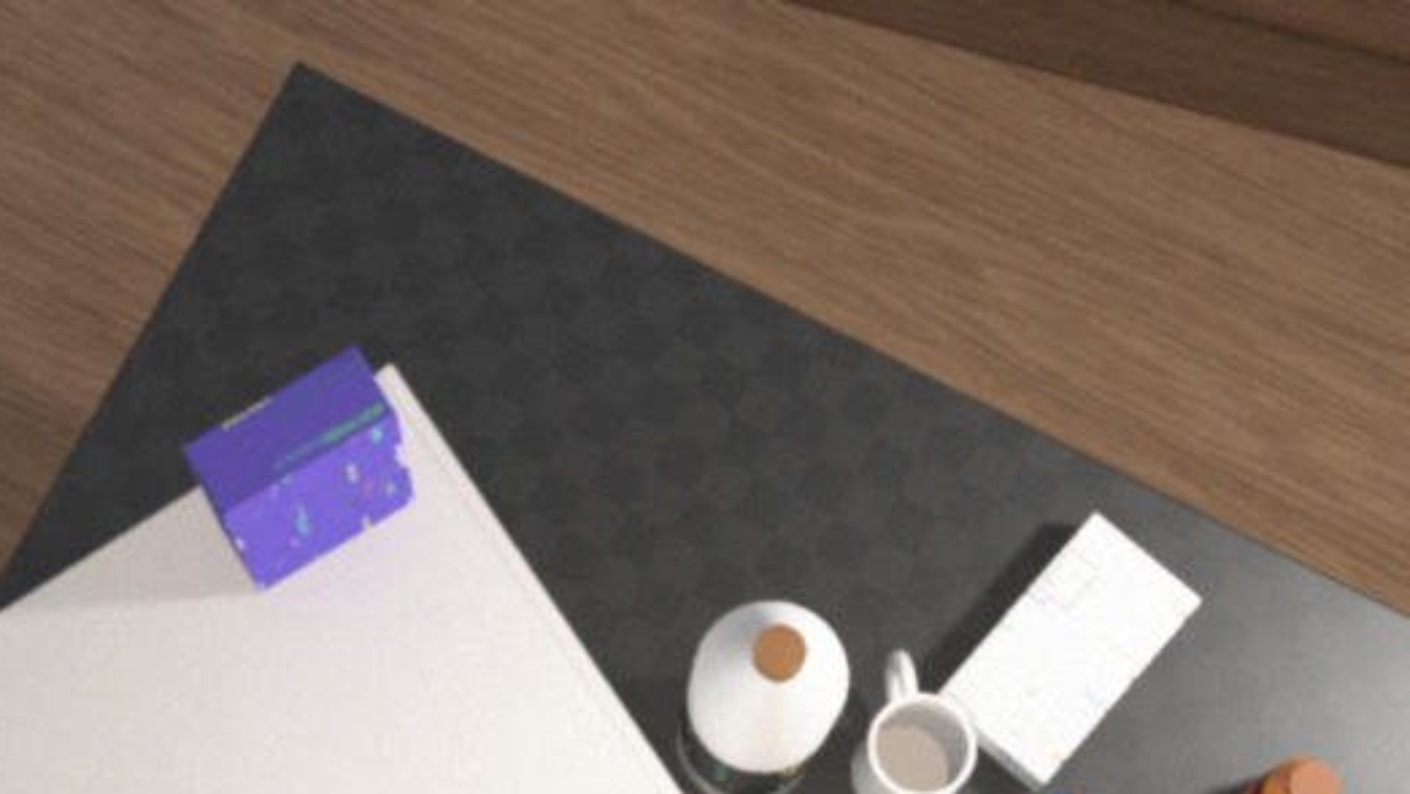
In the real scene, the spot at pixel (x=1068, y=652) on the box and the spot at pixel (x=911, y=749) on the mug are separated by 0.12 m, point to point.
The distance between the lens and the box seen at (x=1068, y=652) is 1.84 m.
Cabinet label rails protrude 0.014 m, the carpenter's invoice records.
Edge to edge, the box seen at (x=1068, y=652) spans 0.08 m.
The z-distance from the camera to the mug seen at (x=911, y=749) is 1.87 m.
